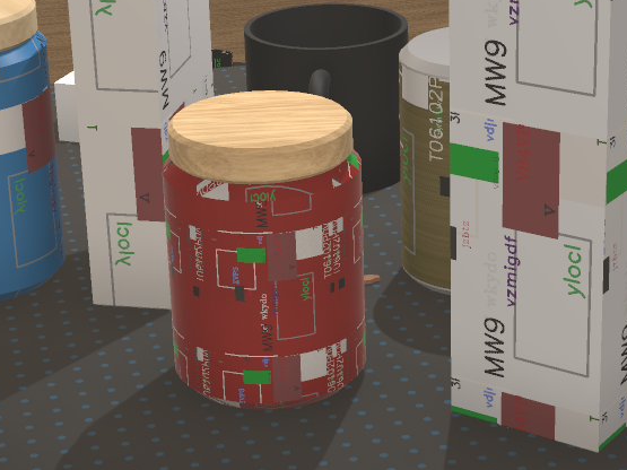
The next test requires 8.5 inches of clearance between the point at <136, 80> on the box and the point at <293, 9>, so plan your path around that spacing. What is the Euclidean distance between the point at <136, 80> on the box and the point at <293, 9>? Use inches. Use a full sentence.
From the point at <136, 80> on the box to the point at <293, 9> it is 8.8 inches.
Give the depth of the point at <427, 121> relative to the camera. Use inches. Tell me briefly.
The scene depth at the point at <427, 121> is 33.5 inches.
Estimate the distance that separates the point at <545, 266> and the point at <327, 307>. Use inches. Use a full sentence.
Taking depth into account, the point at <545, 266> and the point at <327, 307> are 3.7 inches apart.
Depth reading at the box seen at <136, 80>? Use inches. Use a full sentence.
The box seen at <136, 80> has a depth from the camera of 32.8 inches.
